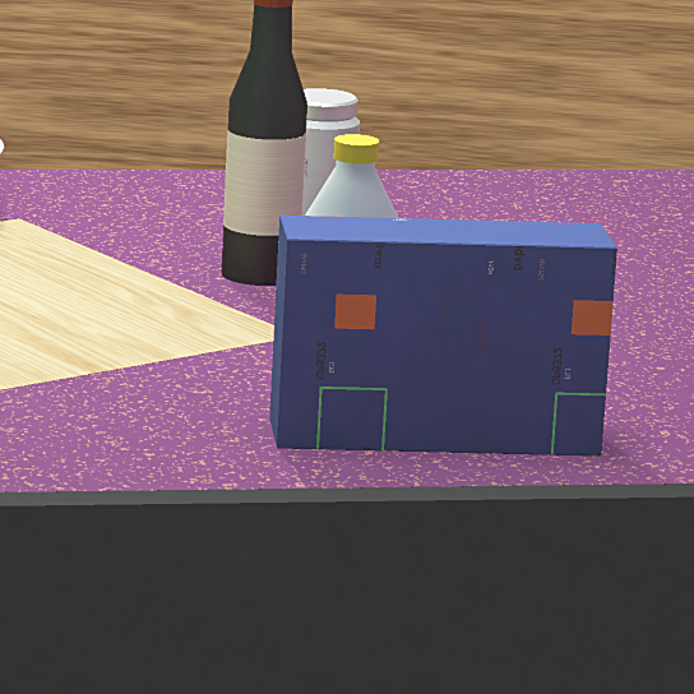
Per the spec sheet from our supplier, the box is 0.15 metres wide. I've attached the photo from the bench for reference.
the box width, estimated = 0.15 metres.
